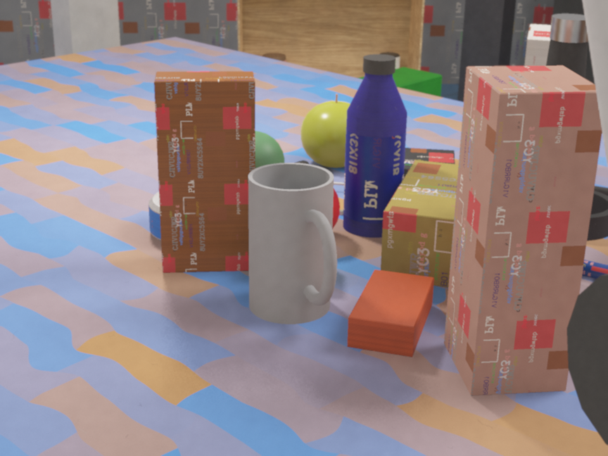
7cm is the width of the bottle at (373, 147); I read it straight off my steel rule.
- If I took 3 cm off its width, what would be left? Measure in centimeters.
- 4 cm
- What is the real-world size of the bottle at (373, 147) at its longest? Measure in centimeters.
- Approx. 21.9 cm
